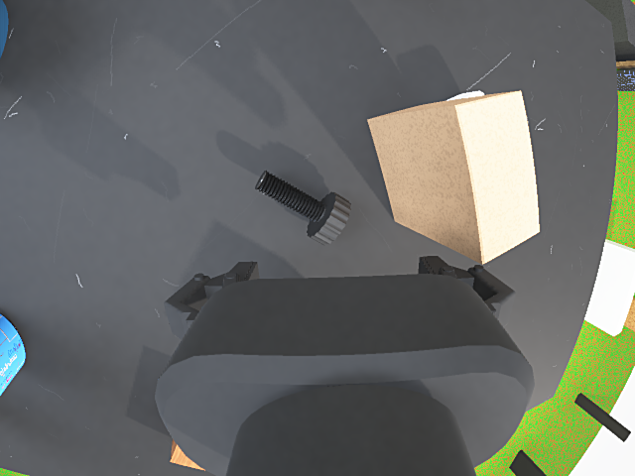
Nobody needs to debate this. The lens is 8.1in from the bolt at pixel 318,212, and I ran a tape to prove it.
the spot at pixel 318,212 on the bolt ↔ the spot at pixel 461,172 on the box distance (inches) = 3.7
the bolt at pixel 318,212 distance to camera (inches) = 8.1
